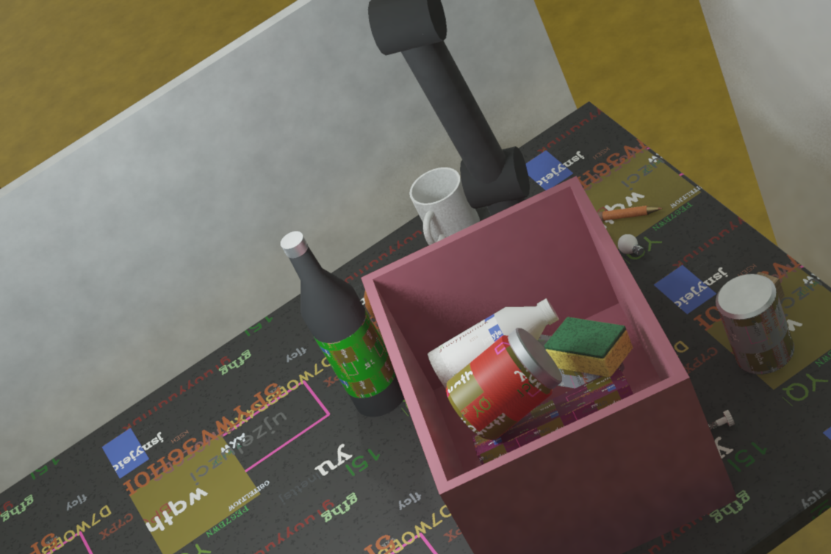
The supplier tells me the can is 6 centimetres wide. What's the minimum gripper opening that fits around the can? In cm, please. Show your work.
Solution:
Physical size ≈ 6.0 cm (your figure)
No estimate is needed, so the answer is 6.0 cm.
